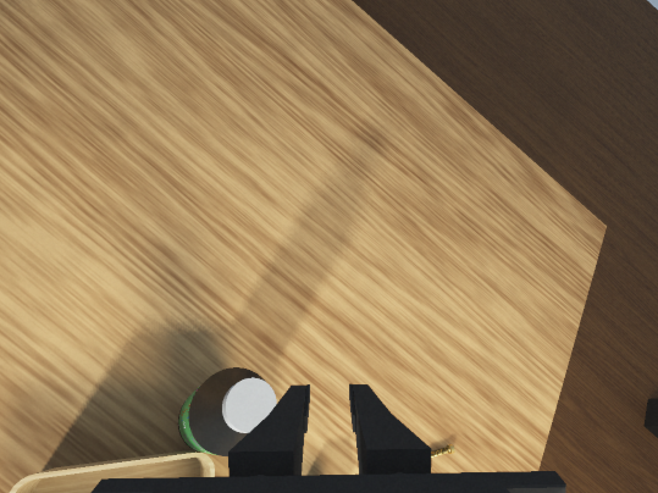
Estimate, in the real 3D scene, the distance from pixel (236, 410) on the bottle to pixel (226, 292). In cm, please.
22.2 cm

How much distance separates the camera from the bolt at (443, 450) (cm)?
46.9 cm

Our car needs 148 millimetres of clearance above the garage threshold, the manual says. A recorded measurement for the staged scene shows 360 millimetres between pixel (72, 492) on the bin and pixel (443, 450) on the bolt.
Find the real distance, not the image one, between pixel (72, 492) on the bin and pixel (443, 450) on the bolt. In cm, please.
36 cm

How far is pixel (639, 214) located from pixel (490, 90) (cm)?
98.9 cm

